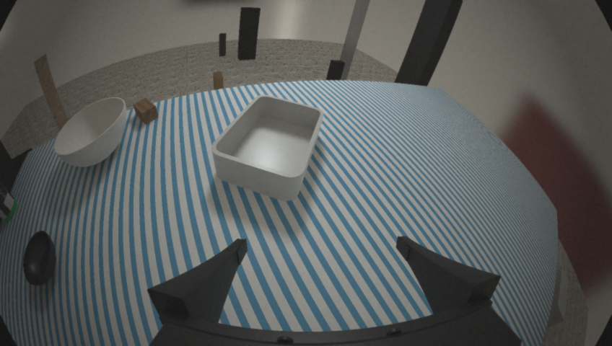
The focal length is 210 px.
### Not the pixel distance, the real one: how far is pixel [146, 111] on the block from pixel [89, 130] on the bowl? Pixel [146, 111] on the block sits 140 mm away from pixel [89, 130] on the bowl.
140 mm

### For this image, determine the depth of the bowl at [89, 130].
249 mm

